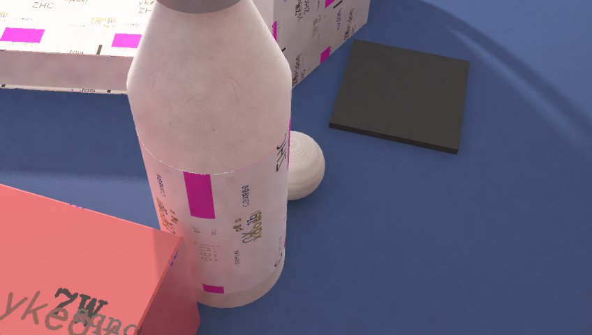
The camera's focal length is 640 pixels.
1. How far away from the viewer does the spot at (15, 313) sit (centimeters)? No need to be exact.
21 cm
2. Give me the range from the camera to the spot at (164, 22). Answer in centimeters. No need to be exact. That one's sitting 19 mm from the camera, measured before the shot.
About 19 cm, going by the photo. Is 19 mm a typo?
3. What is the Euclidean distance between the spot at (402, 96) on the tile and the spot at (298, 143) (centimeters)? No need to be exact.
9 cm
